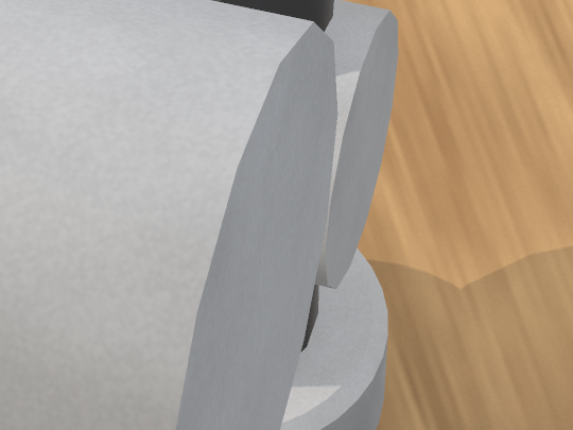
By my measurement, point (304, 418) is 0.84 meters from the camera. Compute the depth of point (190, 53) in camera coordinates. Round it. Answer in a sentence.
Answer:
The depth is 0.34 meters.
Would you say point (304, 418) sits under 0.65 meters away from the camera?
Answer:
nope
